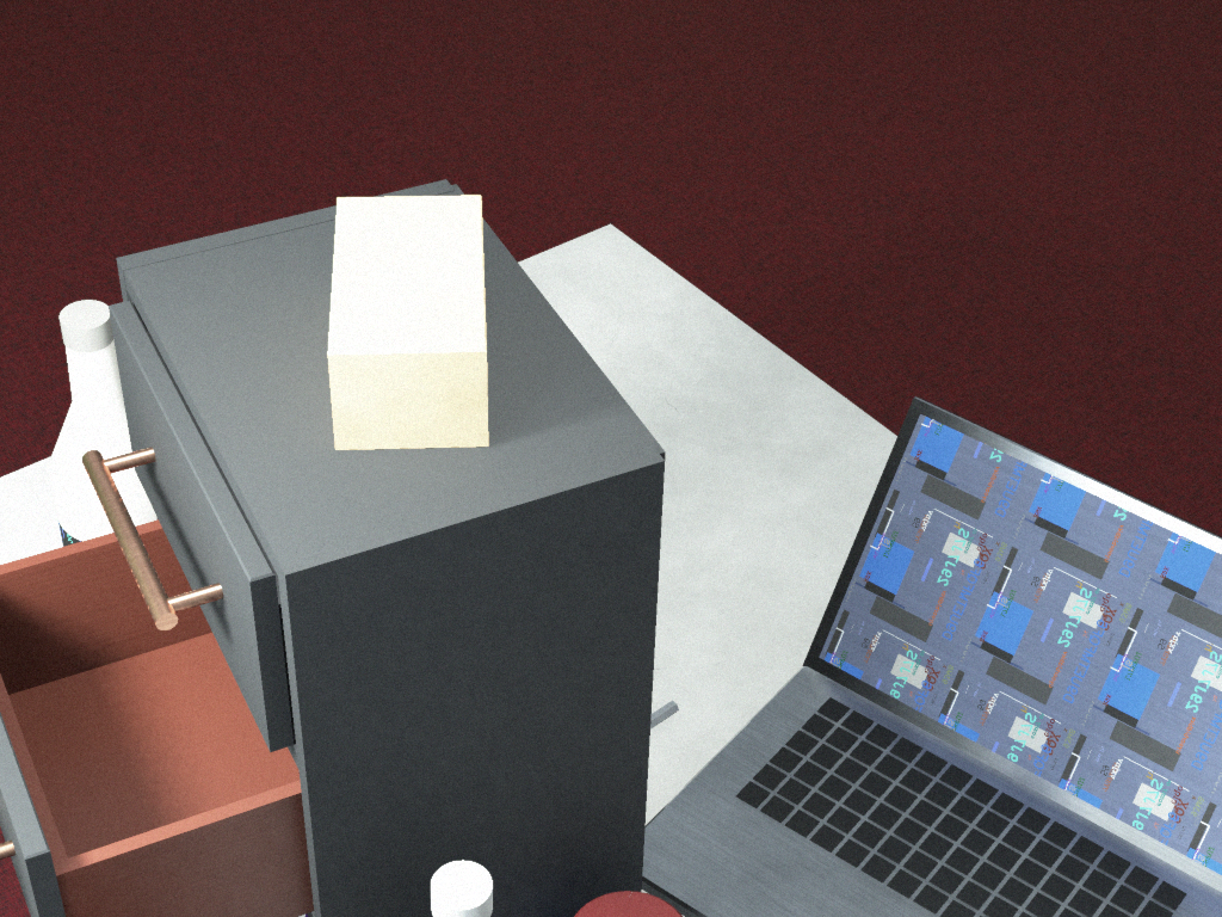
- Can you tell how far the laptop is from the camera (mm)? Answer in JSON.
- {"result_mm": 1366}
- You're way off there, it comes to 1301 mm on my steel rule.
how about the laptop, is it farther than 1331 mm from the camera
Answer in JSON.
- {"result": false}
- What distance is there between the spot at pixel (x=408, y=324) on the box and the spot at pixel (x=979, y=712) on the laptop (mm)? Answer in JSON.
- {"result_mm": 545}
